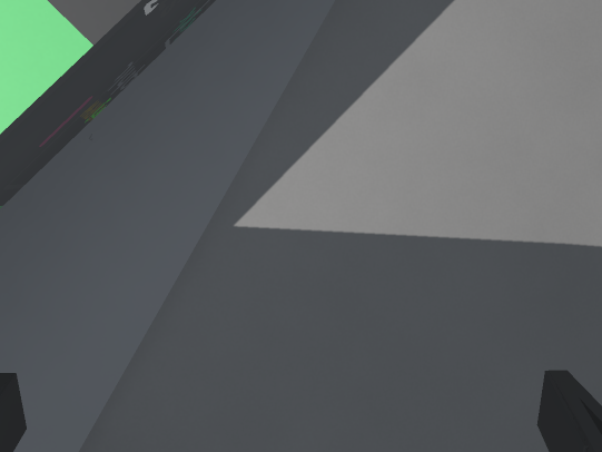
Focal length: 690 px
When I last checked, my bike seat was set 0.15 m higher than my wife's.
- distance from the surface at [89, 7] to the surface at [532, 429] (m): 0.162
